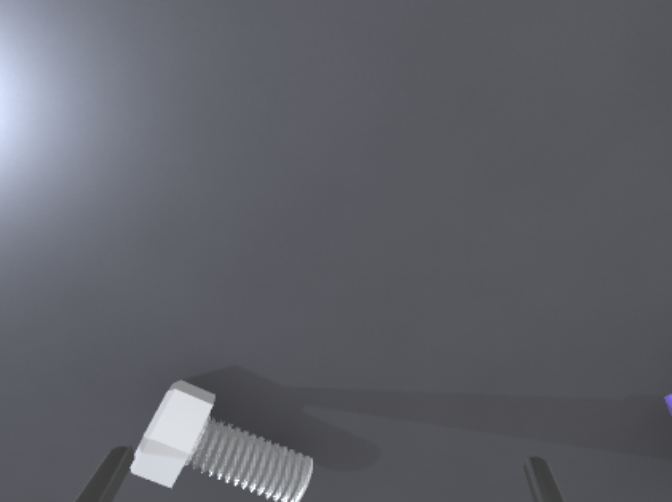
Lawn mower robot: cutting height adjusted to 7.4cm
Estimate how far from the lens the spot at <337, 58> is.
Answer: 12.1cm
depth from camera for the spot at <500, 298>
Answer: 14.1cm
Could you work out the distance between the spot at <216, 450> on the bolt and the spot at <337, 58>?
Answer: 10.8cm
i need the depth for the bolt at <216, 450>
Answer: 14.6cm
